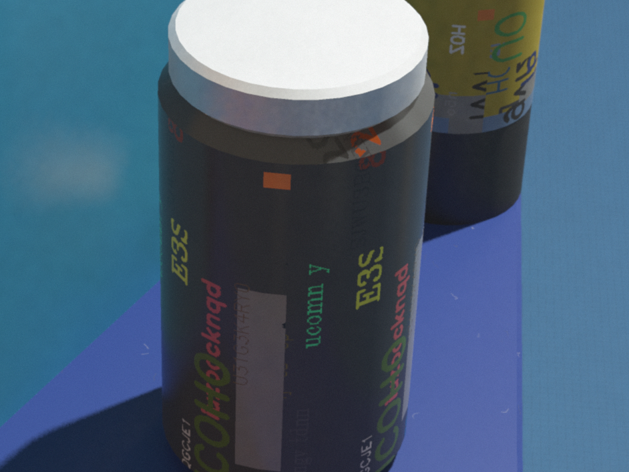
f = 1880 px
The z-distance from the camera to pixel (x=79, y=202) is 594 millimeters.
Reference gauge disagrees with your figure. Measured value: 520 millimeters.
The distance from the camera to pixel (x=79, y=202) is 520 millimeters.
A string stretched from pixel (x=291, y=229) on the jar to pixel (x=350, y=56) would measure 43 millimeters.
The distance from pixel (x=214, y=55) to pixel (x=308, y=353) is 80 millimeters.
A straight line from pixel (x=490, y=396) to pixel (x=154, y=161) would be 119 millimeters long.
